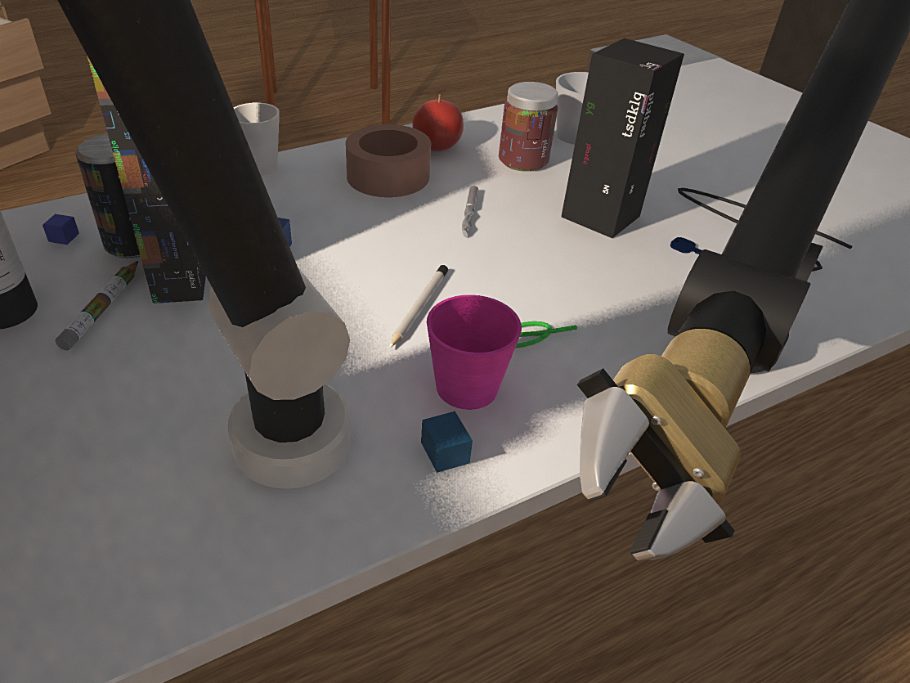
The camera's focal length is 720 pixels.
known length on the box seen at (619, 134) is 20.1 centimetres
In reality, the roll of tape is 10.3 centimetres wide.
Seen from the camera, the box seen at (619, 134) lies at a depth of 75.5 centimetres.
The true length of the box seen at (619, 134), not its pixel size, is 20.1 centimetres.
